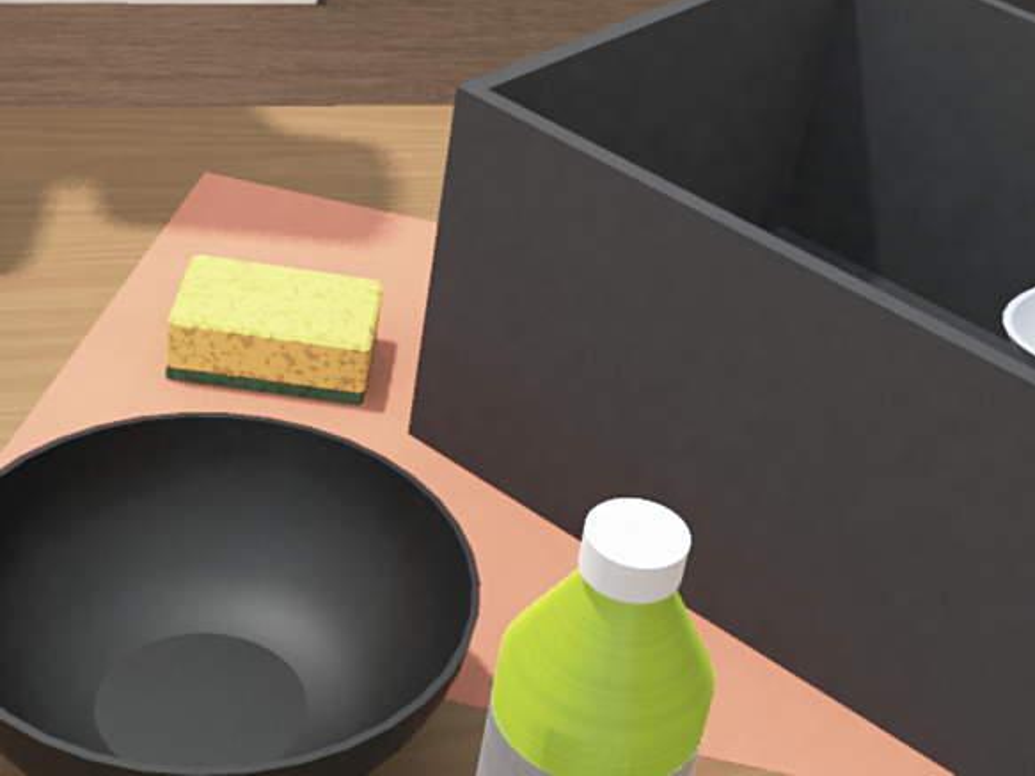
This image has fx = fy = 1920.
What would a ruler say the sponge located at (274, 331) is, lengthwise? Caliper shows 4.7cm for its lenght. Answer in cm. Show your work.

Real span ≈ 4.7 cm (given)
So the length is 4.7 cm.
